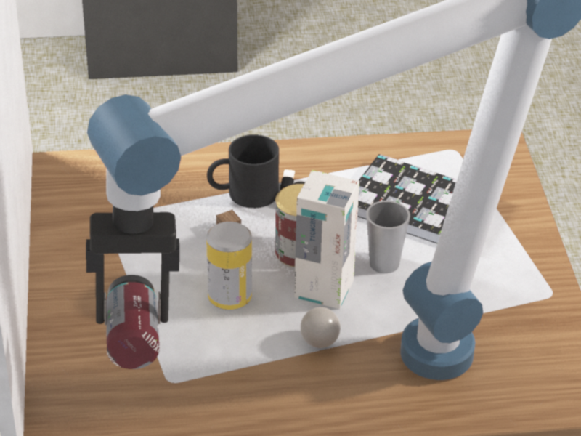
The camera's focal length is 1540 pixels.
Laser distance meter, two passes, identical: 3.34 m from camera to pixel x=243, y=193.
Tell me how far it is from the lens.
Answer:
3.34 m.
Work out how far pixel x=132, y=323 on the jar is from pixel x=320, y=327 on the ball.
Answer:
About 0.56 m.
